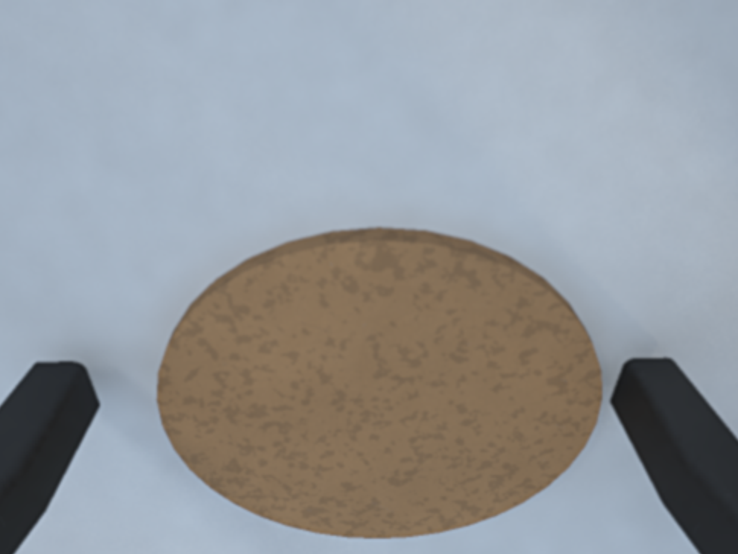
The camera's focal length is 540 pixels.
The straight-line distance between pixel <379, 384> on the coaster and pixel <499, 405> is 2.4 cm.
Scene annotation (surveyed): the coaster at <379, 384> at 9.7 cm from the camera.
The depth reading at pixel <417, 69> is 6.8 cm.
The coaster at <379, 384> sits 9.7 cm from the camera.
